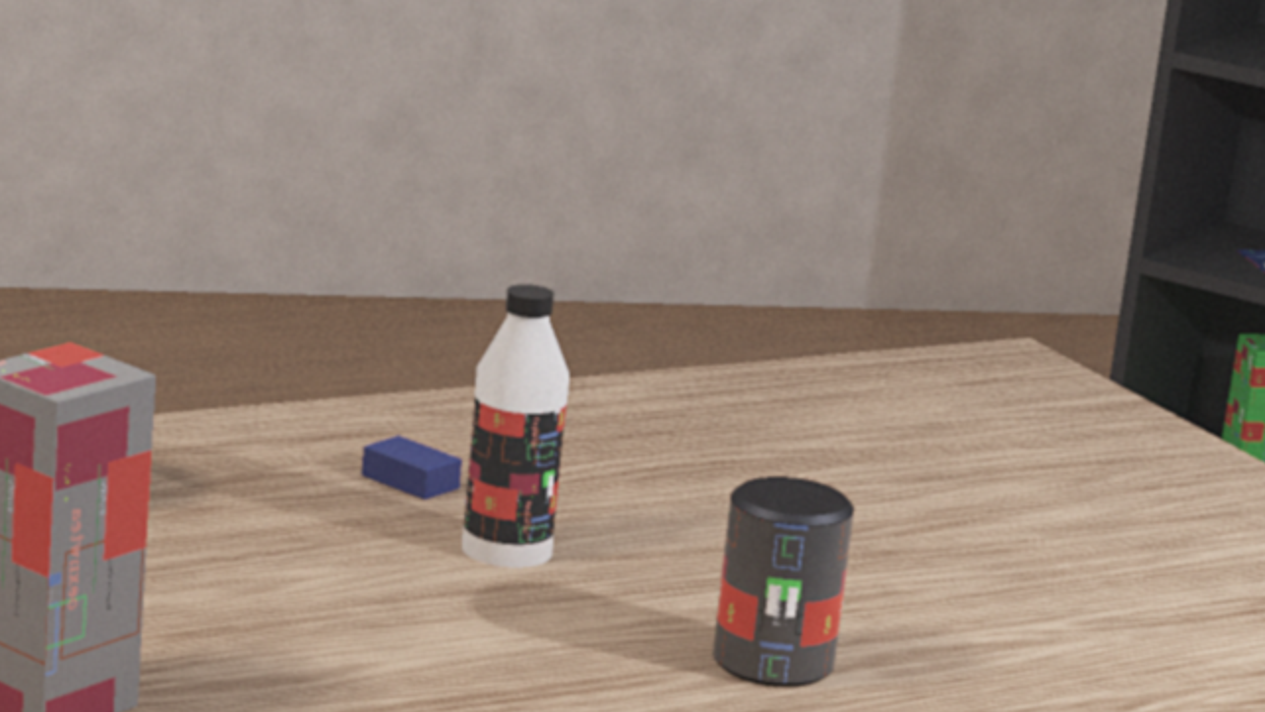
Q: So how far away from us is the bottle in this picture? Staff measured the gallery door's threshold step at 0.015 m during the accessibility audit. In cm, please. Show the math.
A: True span ≈ 18.2 cm
Edges: (505, 566), (530, 286)
Span in pixels = √((530 − 505)² + (566 − 286)²) = 281 px
Focal length ≈ 3510 px
Depth = focal length × true span / span in pixels = 3510 × 18.2 / 281 = 227.3 cm
